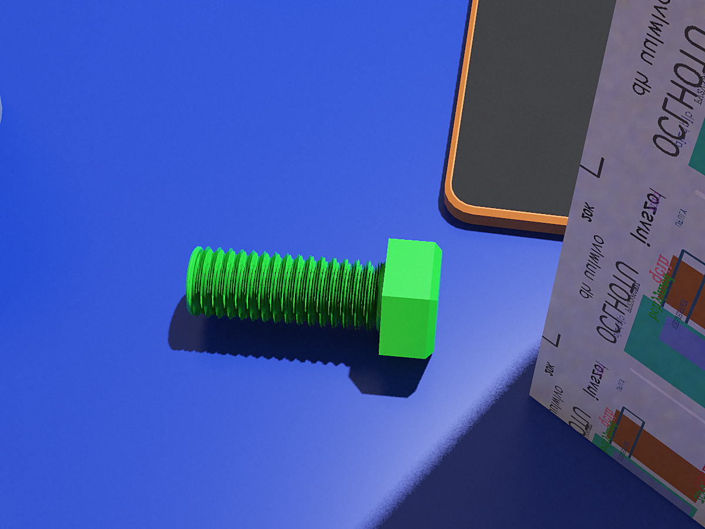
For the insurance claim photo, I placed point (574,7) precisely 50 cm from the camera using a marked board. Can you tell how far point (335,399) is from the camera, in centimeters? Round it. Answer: About 42 cm
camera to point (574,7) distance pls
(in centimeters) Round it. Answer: 50 cm
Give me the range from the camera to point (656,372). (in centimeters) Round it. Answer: About 34 cm
